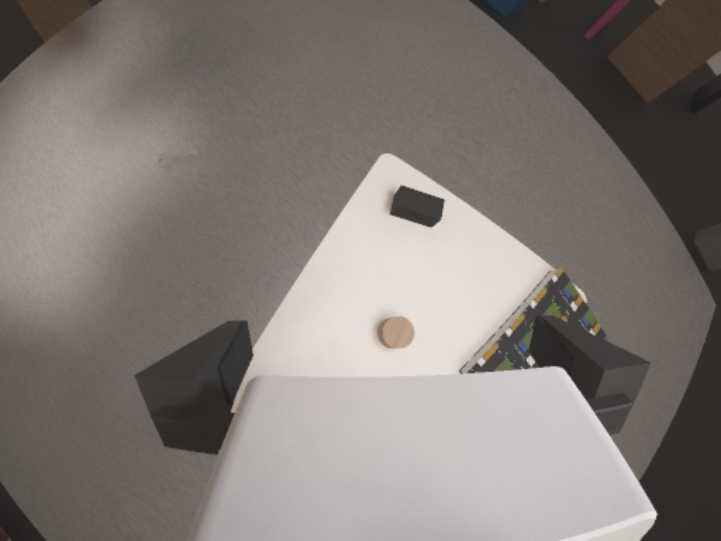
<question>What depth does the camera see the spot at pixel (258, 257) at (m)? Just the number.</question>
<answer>0.441</answer>
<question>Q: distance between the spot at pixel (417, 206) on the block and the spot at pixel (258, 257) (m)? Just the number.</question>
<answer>0.204</answer>
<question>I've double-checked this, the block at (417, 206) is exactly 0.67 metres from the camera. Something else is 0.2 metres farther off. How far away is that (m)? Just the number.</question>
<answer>0.87</answer>
